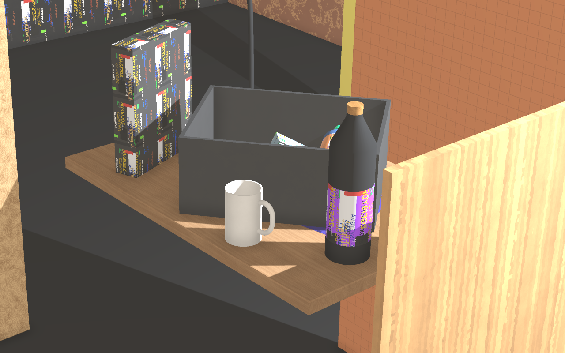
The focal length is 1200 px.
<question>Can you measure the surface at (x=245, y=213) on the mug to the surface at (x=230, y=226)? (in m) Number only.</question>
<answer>0.05</answer>
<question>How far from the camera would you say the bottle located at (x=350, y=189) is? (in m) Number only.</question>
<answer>2.2</answer>
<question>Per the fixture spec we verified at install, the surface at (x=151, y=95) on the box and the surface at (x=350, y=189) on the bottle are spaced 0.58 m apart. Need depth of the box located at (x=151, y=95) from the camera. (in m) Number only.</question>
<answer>2.55</answer>
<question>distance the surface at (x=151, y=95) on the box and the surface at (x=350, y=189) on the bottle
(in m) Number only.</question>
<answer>0.58</answer>
